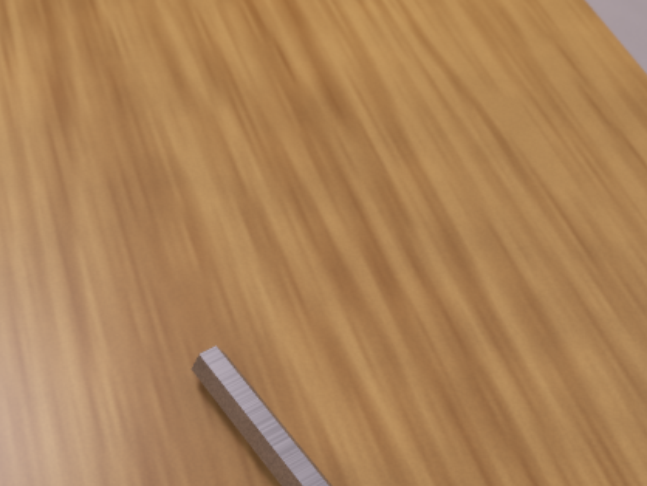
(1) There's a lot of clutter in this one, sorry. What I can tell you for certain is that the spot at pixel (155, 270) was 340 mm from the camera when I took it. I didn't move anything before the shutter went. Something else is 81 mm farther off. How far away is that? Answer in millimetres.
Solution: 421 mm
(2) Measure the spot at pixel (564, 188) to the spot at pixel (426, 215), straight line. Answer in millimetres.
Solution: 50 mm
